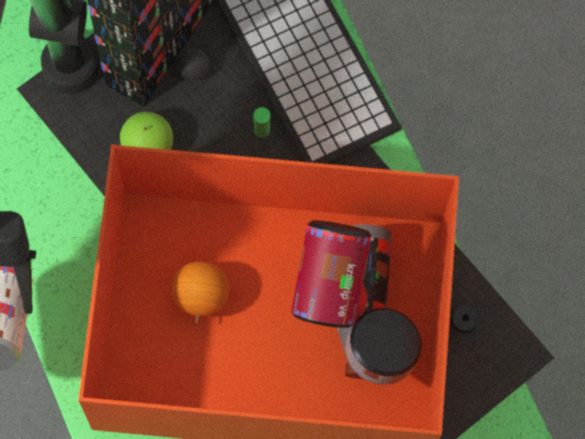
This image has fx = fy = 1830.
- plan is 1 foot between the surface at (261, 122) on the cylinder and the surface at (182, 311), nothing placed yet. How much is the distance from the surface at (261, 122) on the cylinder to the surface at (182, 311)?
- 0.8 feet
